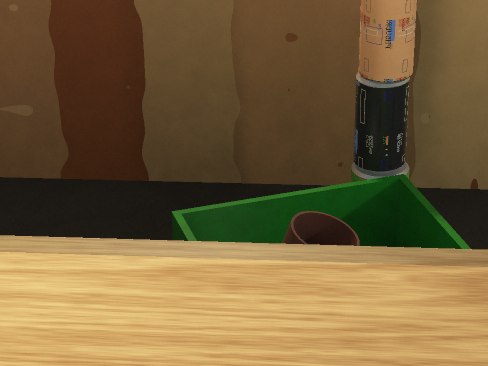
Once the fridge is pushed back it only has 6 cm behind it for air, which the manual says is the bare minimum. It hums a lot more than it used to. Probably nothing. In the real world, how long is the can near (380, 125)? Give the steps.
Depth ≈ 178.5 cm
Endpoints: (378, 173), (382, 84)
Size in pixels = √((382 - 378)² + (173 - 84)²) = 89 px
Focal length ≈ 1440 px
Real size = depth × size in pixels / focal length = 178.5 × 89 / 1440 = 11.0 cm
